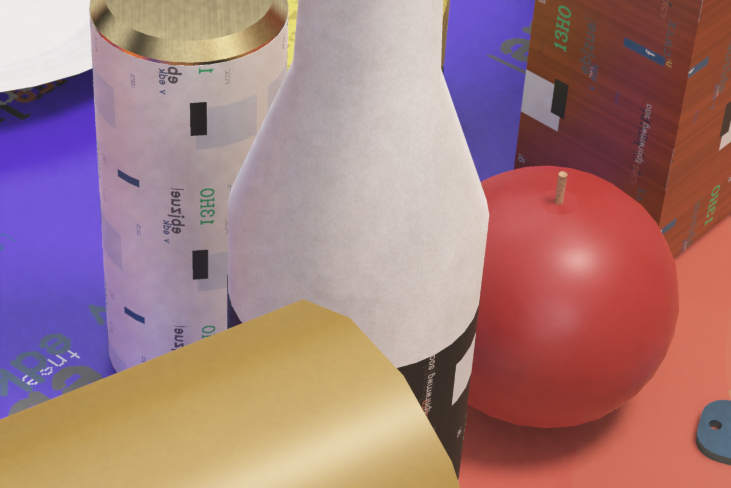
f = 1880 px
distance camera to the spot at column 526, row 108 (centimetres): 62.6
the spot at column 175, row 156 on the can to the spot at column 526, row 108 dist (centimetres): 16.3
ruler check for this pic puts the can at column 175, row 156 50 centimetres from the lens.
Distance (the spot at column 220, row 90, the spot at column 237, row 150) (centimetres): 2.2
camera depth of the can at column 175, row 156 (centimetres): 50
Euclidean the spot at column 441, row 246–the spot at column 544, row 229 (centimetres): 12.5
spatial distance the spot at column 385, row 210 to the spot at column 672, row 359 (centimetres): 22
